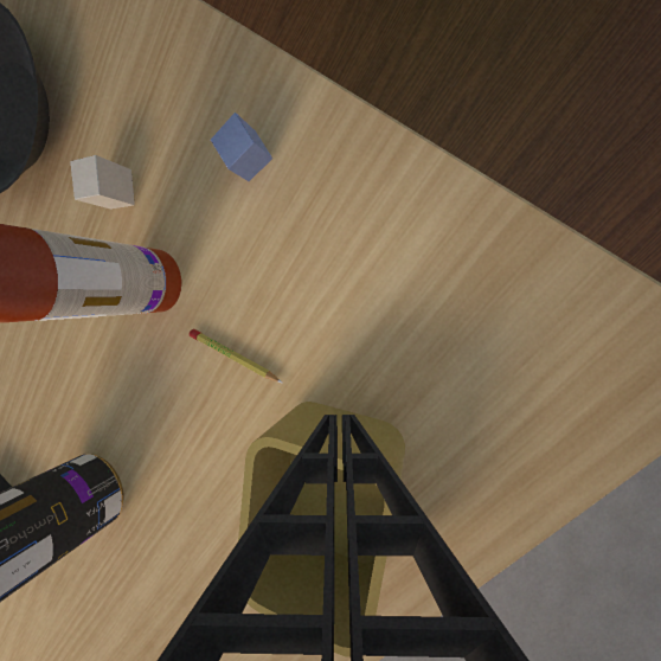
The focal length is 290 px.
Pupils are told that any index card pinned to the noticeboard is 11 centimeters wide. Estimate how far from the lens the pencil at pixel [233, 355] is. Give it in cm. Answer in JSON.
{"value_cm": 22.1}
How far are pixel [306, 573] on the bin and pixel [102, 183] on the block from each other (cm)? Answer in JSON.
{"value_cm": 31.4}
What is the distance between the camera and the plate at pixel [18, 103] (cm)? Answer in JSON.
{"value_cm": 26.8}
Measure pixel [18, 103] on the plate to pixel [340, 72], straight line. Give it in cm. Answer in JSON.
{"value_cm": 112.3}
